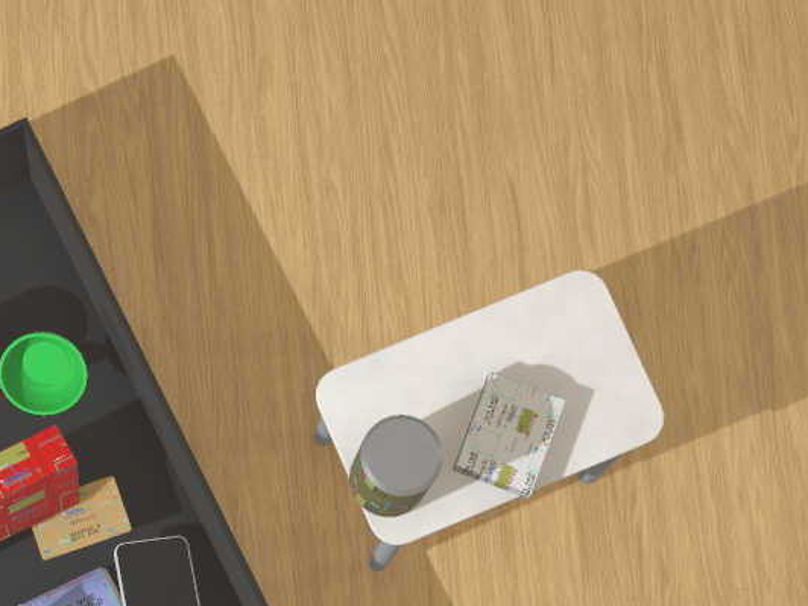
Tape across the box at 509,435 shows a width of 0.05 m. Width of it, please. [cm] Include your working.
Physical span ≈ 5.0 cm, as given
There's nothing to calculate: the width is 5.0 cm.
